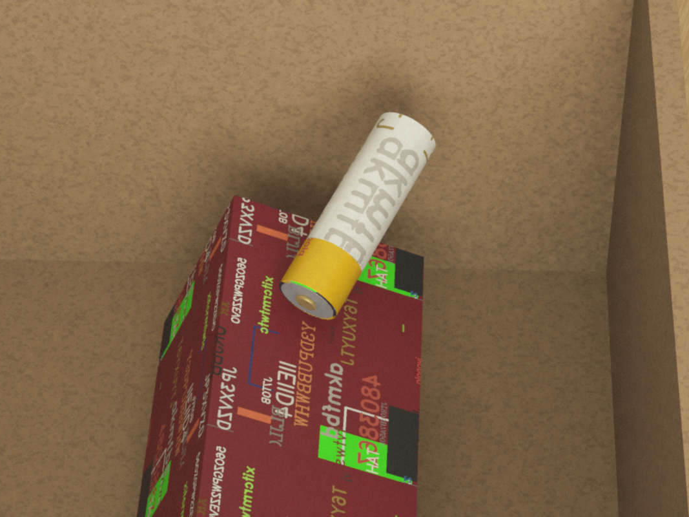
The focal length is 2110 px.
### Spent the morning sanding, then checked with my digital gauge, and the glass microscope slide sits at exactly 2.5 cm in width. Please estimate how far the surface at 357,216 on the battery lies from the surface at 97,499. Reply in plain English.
Looks like 14.6 cm.

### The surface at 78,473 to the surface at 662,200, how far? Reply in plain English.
~25.2 cm

